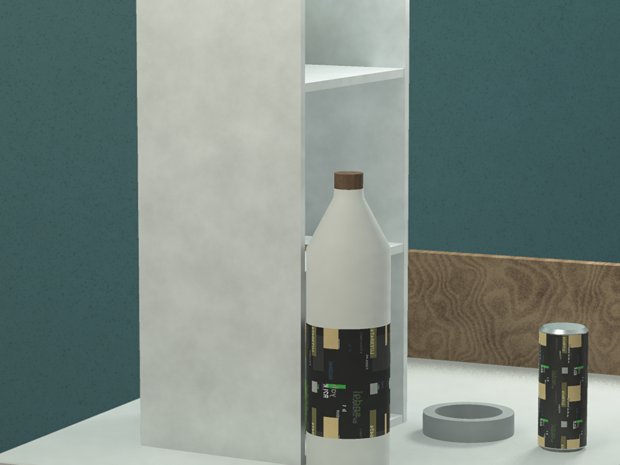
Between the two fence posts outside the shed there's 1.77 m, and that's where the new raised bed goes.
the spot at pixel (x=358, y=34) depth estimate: 2.76 m
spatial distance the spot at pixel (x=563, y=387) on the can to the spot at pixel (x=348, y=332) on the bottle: 0.27 m
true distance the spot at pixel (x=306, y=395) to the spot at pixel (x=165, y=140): 0.31 m
